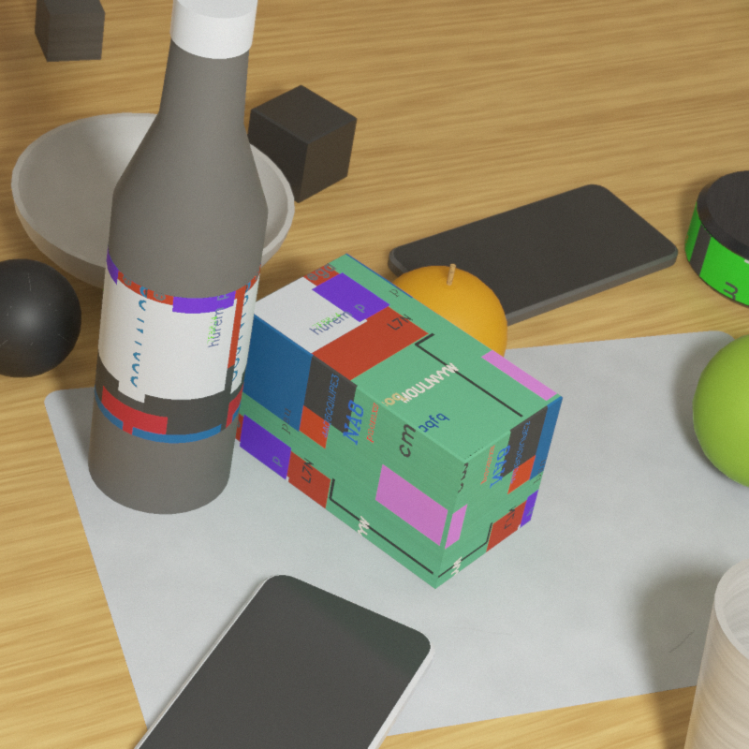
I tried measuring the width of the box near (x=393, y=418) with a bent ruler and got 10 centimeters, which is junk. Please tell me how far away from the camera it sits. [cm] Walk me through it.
Physical size ≈ 9.5 cm
Endpoints: (327, 510), (451, 323)
Size in the image = sqrt((451 - 327)^2 + (510 - 323)^2) = 224 px
Focal length ≈ 2240 px
Depth = focal length * physical size / size in the image = 2240 * 9.5 / 224 = 95.0 cm
